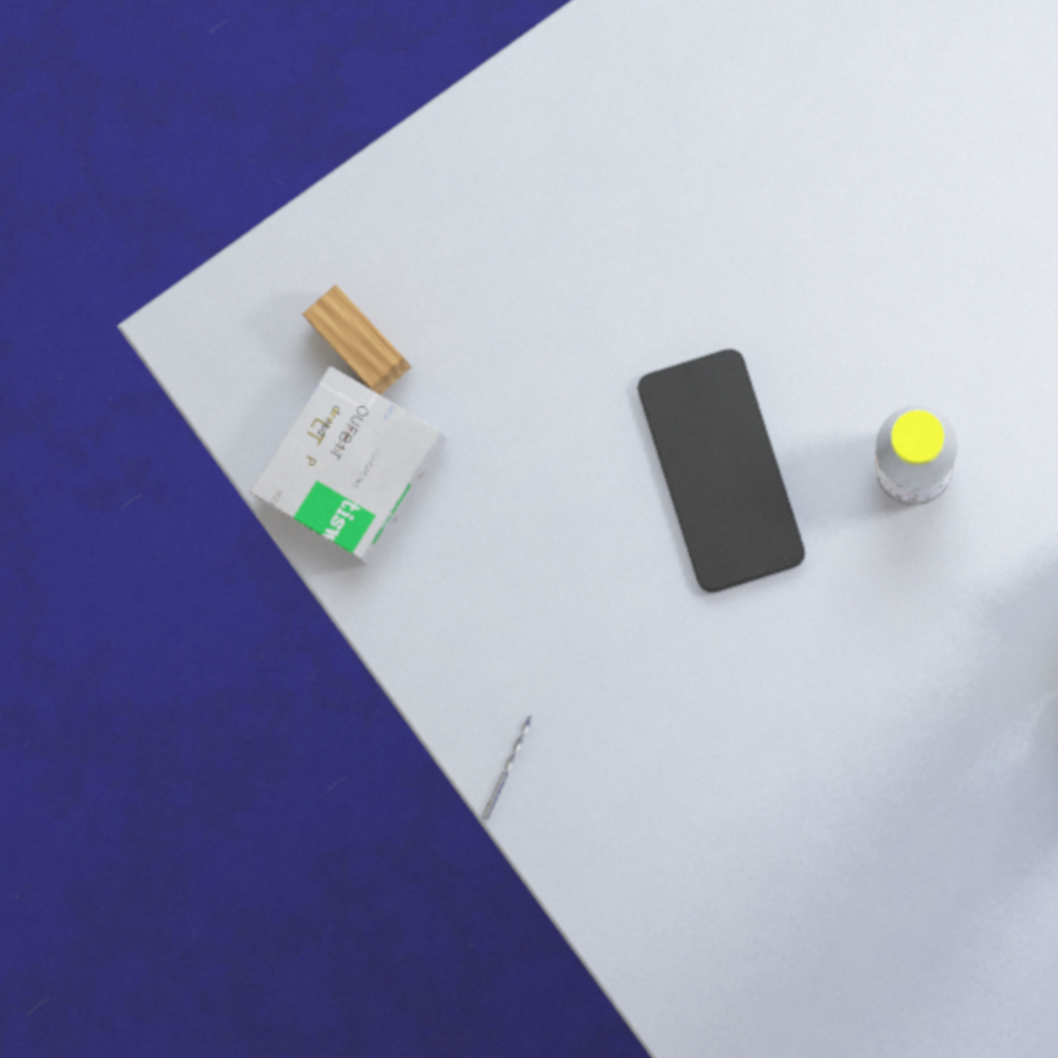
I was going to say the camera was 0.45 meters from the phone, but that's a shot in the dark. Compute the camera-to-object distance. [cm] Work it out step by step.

True size: about 14.1 cm
Endpoints: (687, 360), (755, 579)
Size in the image = sqrt((755 - 687)^2 + (579 - 360)^2) = 229 px
Focal length: about 2670 px
Depth = focal length * true size / size in the image = 2670 * 14.1 / 229 = 164.4 cm
